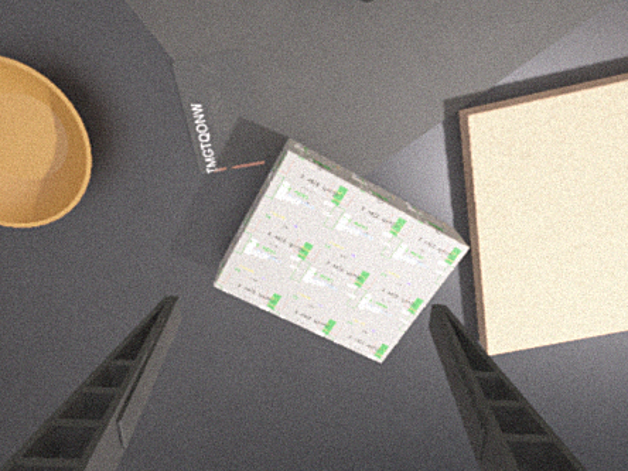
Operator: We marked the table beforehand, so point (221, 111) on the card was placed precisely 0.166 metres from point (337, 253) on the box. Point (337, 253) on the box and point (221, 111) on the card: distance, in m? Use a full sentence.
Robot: The straight-line distance between point (337, 253) on the box and point (221, 111) on the card is 0.166 metres.
